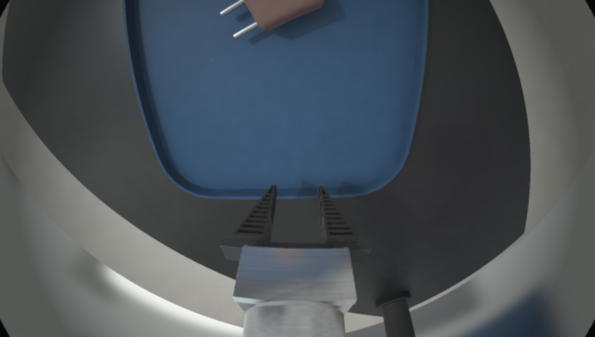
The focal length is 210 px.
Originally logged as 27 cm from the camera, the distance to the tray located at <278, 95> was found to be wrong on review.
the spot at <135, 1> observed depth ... 9 cm
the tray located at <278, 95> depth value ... 14.5 cm
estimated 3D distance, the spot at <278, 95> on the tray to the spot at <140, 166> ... 17.3 cm
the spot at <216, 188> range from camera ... 19.6 cm
